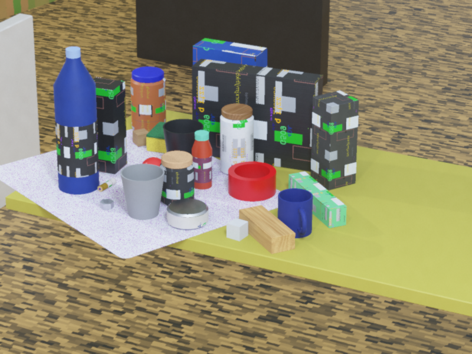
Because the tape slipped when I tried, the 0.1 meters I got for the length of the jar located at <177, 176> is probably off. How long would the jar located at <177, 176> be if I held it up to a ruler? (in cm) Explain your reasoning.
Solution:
Distance ~ 300.7 cm
Opposite edges: (176, 151), (177, 199)
Size in pixels = sqrt((177 - 176)**2 + (199 - 151)**2) = 48 px
Focal length ~ 1450 px
Actual size = distance * size in pixels / focal length = 300.7 * 48 / 1450 = 10.0 cm
